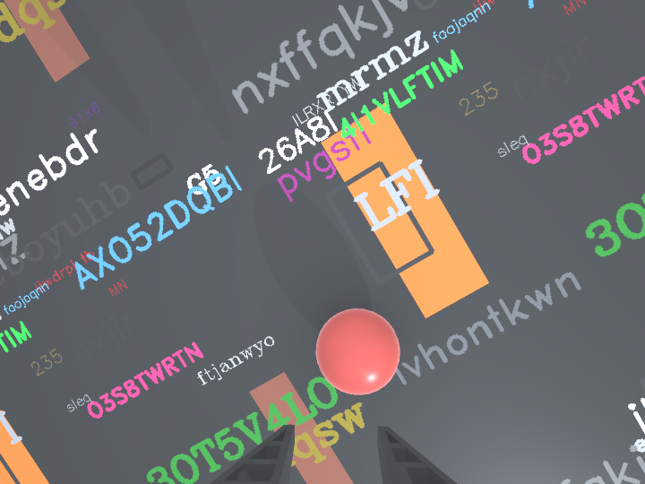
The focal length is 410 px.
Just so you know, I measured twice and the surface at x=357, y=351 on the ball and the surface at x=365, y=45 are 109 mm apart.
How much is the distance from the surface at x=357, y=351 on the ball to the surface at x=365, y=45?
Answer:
109 mm
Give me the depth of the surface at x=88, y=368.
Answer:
about 169 mm
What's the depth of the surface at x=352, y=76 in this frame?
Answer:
about 152 mm
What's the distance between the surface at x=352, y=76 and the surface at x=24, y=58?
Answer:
about 127 mm
